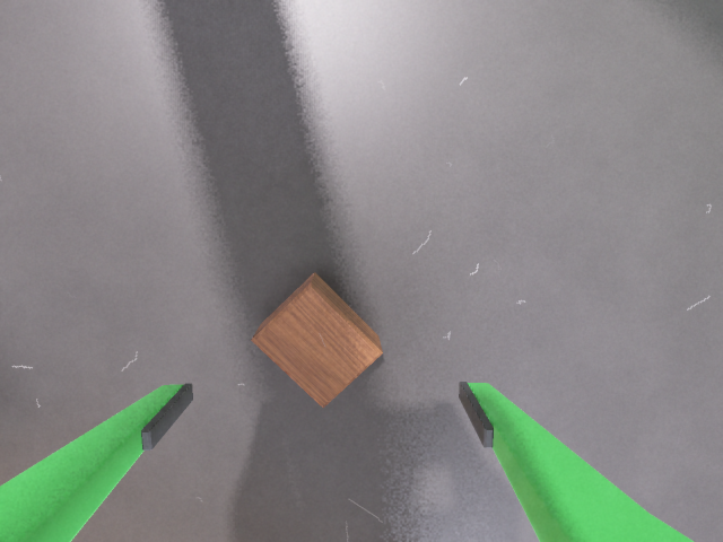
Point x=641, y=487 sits 0.266 meters from the camera.
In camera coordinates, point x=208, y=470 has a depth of 0.253 meters.
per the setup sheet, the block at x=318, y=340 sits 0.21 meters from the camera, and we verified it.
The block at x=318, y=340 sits 0.21 meters from the camera.
